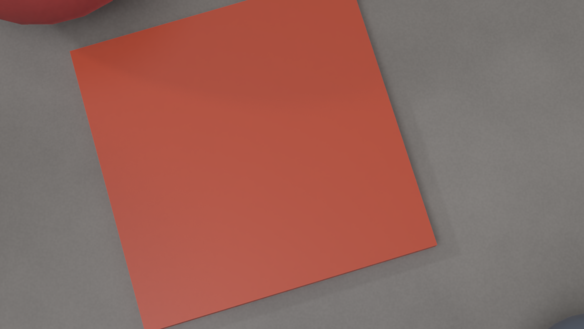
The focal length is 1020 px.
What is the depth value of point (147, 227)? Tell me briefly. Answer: Seen from the camera, point (147, 227) lies at a depth of 29.4cm.
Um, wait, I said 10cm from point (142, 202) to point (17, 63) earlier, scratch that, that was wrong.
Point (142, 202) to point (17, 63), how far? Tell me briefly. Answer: As the crow flies, point (142, 202) to point (17, 63) is 5.9cm.
